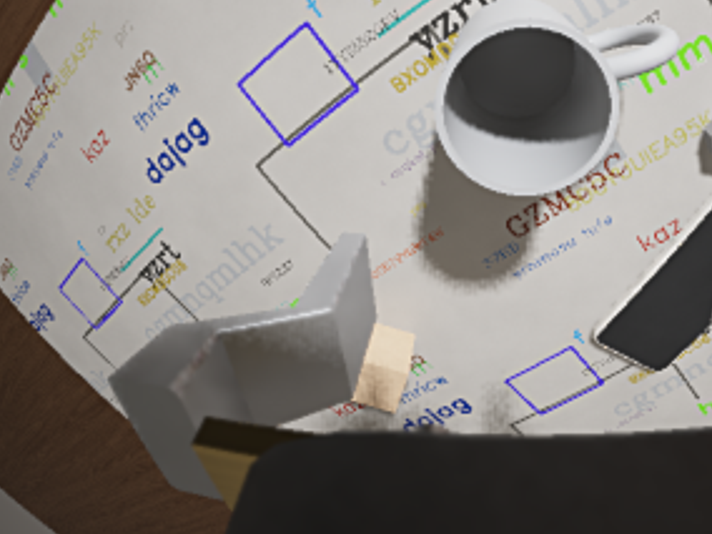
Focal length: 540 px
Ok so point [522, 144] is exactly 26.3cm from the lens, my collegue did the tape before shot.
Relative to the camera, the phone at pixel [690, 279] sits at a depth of 32.8cm.
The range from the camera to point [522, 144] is 26.3cm.
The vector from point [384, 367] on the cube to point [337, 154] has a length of 14.9cm.
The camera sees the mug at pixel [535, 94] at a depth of 29.2cm.
